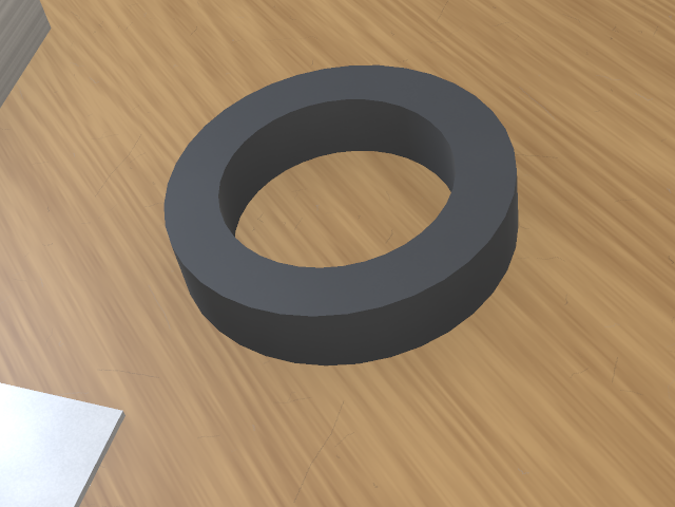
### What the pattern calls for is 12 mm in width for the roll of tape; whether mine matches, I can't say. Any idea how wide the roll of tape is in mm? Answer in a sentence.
The roll of tape has a width of 108 mm.

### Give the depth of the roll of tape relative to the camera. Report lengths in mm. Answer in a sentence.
Along the camera's viewing axis, the roll of tape is 305 mm out.

